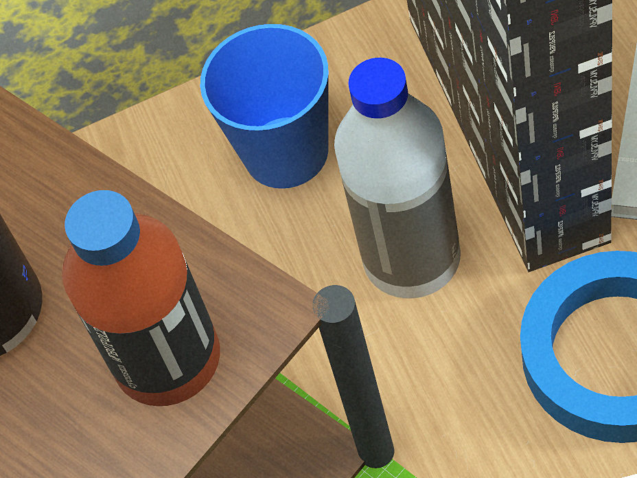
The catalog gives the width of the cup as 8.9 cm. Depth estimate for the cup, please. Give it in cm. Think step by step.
Real size = 8.9 cm (your figure)
Opposite edges: (206, 106), (327, 106)
Size in the image = 327 − 206 = 121 px
Focal length ≈ 1680 px
Distance = focal length × real size ÷ size in the image = 1680 × 8.9 ÷ 121 = 123.6 cm
